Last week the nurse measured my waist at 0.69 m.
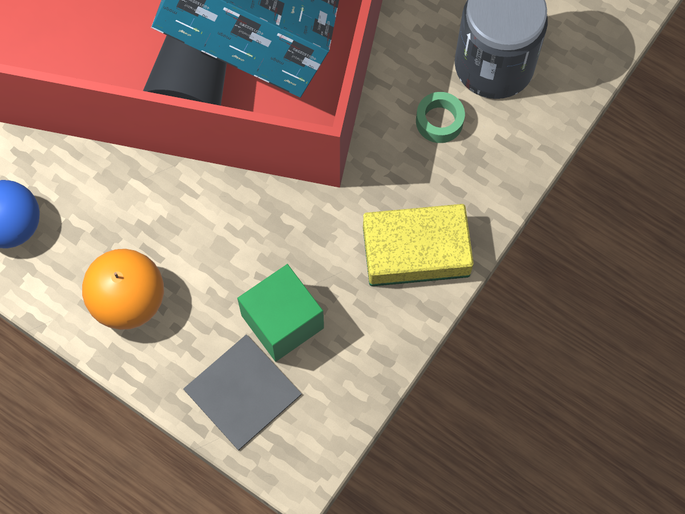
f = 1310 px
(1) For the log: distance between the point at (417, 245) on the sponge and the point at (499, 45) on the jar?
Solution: 0.21 m or so.
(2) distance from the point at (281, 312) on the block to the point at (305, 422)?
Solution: 0.11 m
